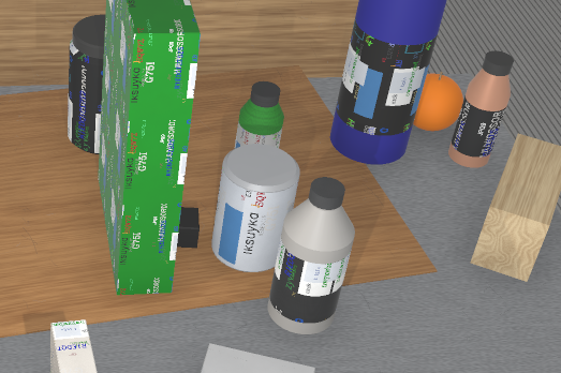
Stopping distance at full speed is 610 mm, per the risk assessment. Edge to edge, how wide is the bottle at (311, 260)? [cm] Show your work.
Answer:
Depth ≈ 101.5 cm
Endpoints: (279, 247), (346, 263)
Size in pixels = √((346 − 279)² + (263 − 247)²) = 69 px
Focal length ≈ 1130 px
True size = depth × size in pixels ÷ focal length = 101.5 × 69 ÷ 1130 = 6.2 cm
